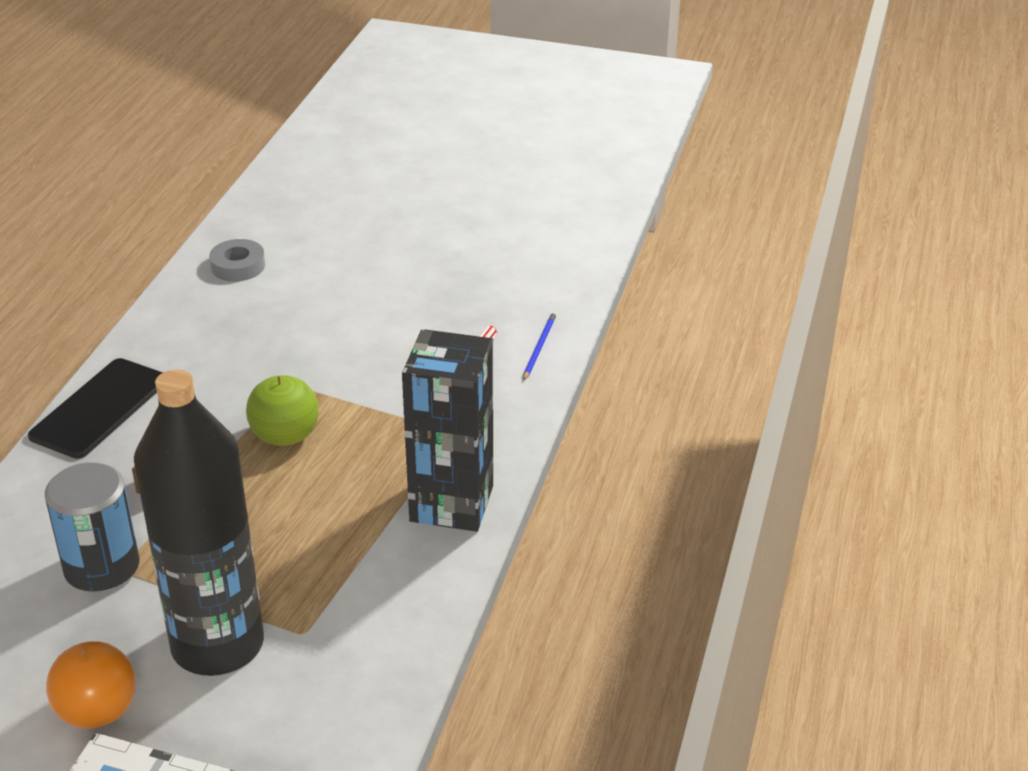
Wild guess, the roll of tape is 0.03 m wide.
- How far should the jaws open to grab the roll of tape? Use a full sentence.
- The width of the roll of tape is 0.07 m.
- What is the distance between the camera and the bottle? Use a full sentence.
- The camera sees the bottle at a depth of 1.33 m.
